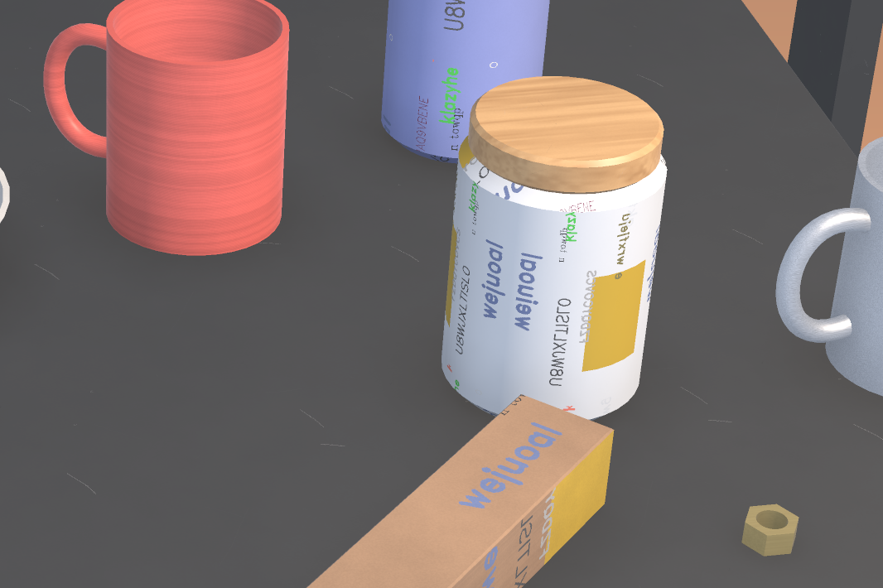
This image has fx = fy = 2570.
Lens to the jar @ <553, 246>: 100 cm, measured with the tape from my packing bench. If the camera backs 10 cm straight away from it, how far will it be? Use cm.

110

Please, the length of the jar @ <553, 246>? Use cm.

13.2

